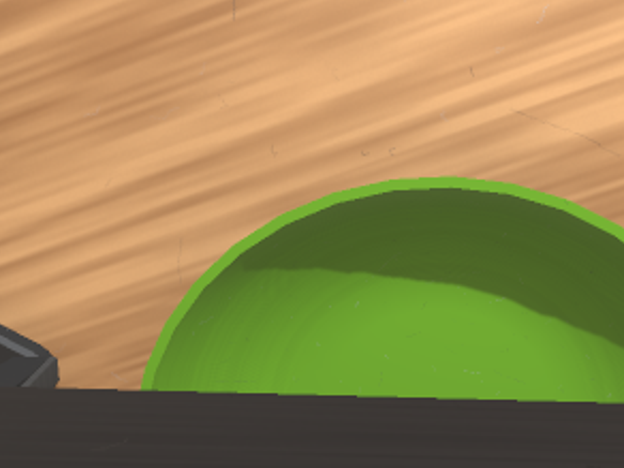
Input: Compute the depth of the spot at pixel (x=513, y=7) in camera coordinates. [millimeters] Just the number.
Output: 205
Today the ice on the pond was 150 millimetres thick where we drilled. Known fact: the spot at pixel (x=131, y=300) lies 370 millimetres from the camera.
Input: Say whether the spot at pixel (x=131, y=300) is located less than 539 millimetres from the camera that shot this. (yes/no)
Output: Yes.
